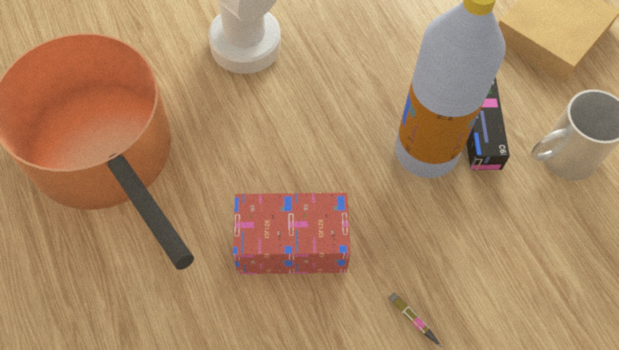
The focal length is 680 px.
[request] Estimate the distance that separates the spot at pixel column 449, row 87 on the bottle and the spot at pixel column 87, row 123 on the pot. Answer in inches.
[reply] 19.7 inches
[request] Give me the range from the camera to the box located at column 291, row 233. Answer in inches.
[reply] 31.4 inches
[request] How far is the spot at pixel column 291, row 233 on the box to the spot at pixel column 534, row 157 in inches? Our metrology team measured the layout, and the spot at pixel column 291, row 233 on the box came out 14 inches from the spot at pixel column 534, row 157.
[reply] 14 inches
